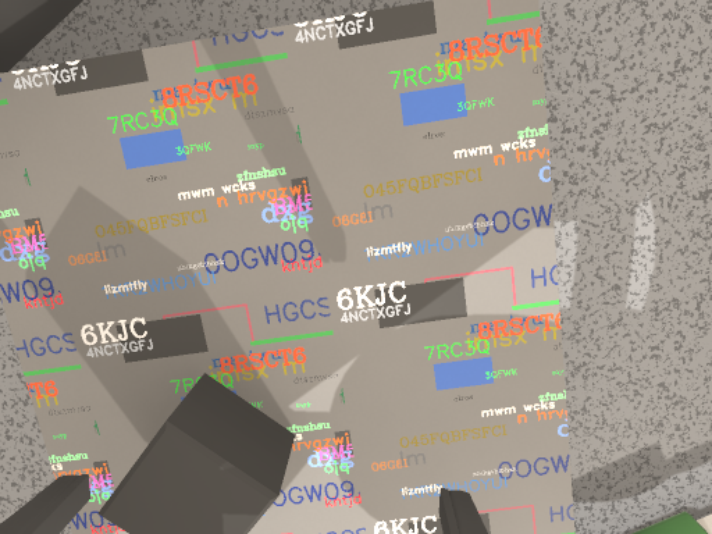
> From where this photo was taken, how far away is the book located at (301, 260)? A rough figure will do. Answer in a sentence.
The book located at (301, 260) has a depth from the camera of 12 cm.
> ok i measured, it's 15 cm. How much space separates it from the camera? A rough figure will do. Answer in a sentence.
The distance from the camera to the book located at (301, 260) is 15 cm.
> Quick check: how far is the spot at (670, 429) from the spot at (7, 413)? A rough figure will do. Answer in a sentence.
The direct distance between the spot at (670, 429) and the spot at (7, 413) works out to 26 cm.
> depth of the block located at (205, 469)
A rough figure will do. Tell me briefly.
The block located at (205, 469) sits 13 cm from the camera.
